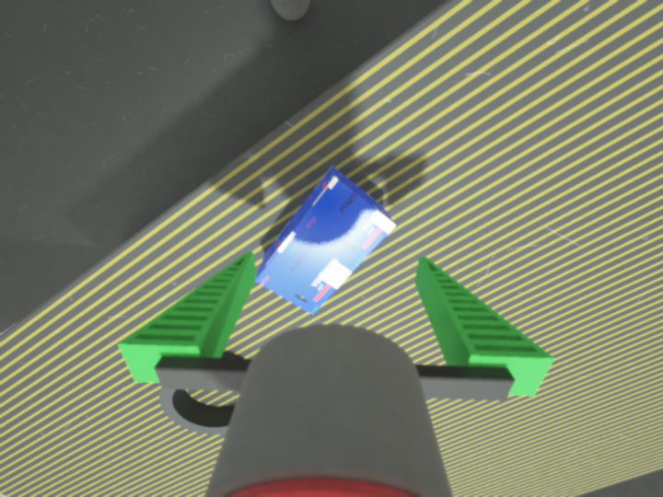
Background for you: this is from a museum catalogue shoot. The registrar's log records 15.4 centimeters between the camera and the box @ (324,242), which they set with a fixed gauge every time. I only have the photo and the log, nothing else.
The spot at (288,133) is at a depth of 16.2 centimeters.
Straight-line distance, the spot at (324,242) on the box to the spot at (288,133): 6.6 centimeters.
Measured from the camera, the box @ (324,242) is 15.4 centimeters away.
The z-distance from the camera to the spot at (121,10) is 51.6 centimeters.
